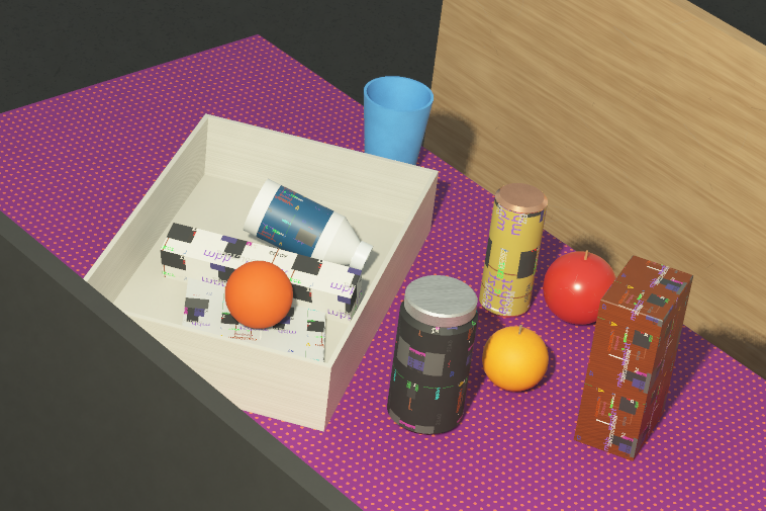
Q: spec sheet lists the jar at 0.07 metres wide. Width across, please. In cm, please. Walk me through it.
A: Actual size = 7.0 cm, as given
There's nothing to calculate: the width is 7.0 cm.
